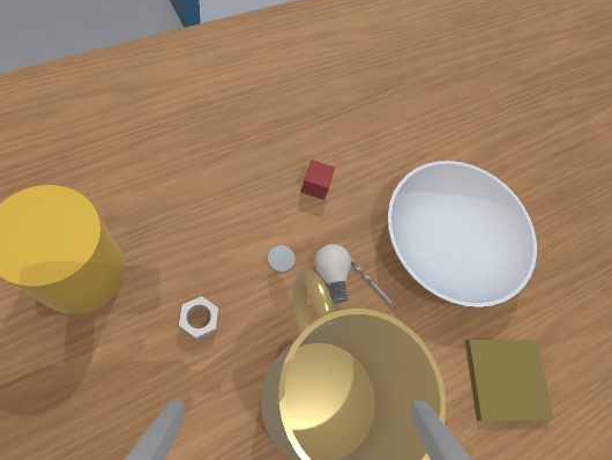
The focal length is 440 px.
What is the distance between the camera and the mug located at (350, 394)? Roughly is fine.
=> Approximately 13 in
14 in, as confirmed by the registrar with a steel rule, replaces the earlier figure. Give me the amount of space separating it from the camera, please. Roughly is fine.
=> 14 in
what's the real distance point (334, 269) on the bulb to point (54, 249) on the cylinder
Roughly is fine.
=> Approximately 8 in
